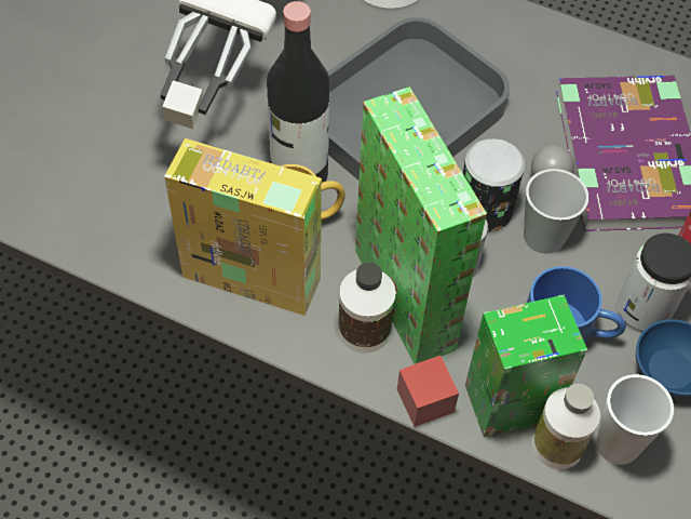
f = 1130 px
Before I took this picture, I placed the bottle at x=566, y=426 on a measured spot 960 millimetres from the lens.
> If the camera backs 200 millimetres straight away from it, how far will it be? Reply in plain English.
Going by the figure you gave, it's 1160 millimetres.
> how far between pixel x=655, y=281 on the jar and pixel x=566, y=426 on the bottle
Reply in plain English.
171 millimetres
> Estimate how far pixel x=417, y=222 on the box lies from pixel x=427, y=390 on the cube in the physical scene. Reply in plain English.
Straight line: 177 millimetres.
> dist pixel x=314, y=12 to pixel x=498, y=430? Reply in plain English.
I get 559 millimetres.
